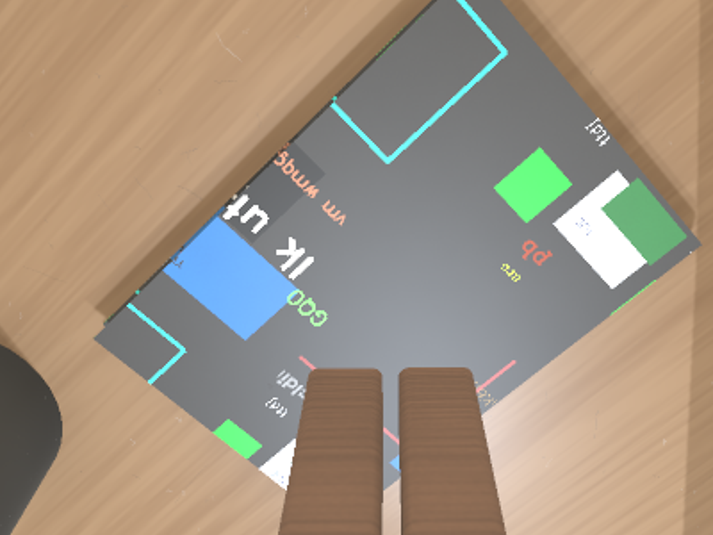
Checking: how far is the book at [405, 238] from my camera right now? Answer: 259 millimeters
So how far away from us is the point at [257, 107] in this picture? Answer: 254 millimeters
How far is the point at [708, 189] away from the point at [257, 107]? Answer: 157 millimeters
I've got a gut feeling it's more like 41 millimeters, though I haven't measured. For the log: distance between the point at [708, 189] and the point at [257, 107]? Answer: 157 millimeters
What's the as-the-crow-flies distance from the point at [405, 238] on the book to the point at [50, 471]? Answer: 176 millimeters
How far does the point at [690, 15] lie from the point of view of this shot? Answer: 241 millimeters
